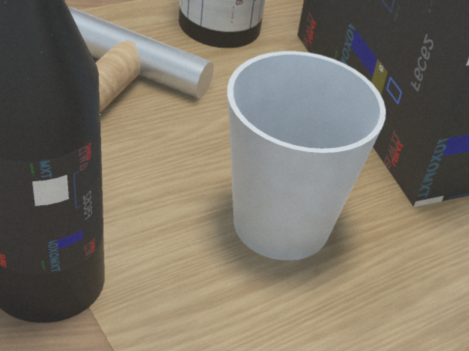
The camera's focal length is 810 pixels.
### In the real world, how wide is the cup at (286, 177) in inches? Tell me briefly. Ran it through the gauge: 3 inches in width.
The true width of the cup at (286, 177) is 3 inches.

